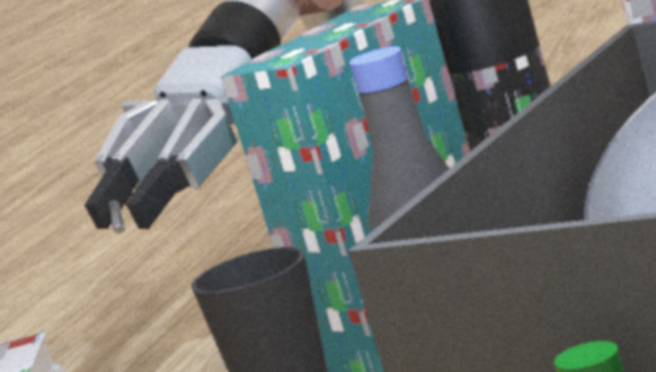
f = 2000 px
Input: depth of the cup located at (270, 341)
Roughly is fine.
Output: Looks like 121 cm.
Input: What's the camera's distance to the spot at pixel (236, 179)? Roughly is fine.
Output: The camera is 196 cm from the spot at pixel (236, 179).
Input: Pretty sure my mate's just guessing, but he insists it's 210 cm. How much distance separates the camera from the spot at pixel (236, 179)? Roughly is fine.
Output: Approximately 196 cm.
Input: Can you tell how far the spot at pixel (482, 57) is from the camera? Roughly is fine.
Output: I'd say 141 cm.
